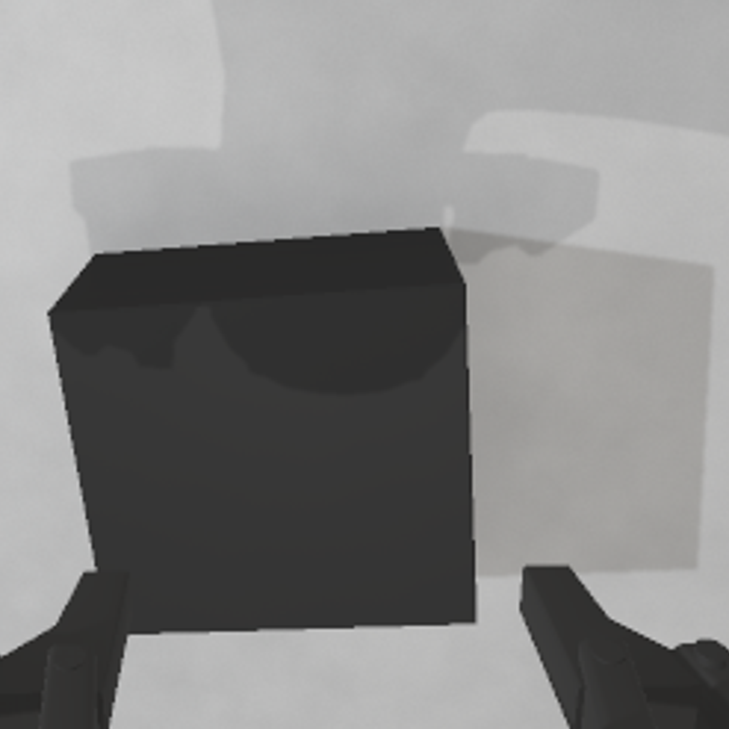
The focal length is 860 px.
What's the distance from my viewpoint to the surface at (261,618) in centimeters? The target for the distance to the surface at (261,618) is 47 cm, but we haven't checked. Close to 23.9 centimetres.
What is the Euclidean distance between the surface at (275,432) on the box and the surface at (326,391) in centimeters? approx 1.7 centimetres
